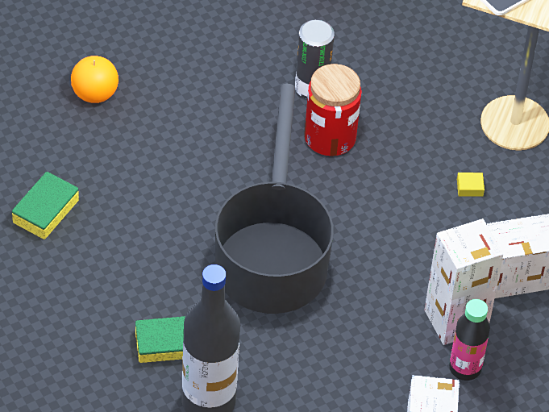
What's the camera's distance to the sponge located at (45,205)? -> 350 centimeters
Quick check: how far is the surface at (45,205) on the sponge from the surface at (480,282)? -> 66 centimeters
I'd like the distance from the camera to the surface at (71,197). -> 351 centimeters
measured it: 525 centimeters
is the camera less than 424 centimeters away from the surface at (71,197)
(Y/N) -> N
